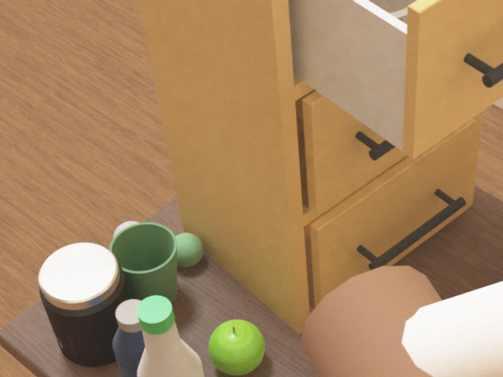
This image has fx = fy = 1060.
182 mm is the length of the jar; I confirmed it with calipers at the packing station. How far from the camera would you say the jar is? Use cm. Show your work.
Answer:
True size = 18.2 cm (from the question)
Opposite edges: (70, 244), (106, 364)
Apparent size = √((106 - 70)² + (364 - 244)²) = 125 px
Depth = focal length · true size / apparent size = 1060 · 18.2 / 125 = 154.3 cm
